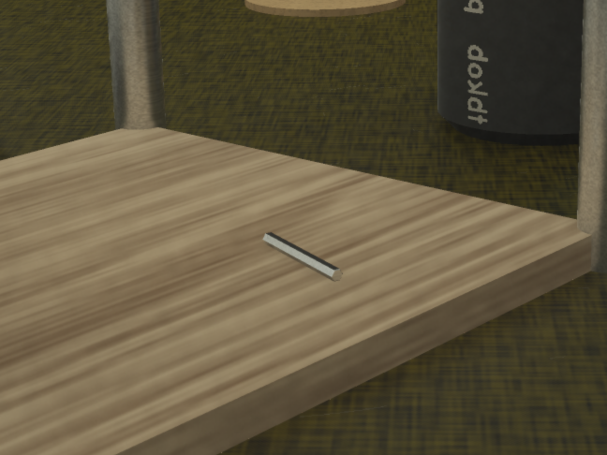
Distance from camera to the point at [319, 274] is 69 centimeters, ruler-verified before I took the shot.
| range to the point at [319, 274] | 69 centimeters |
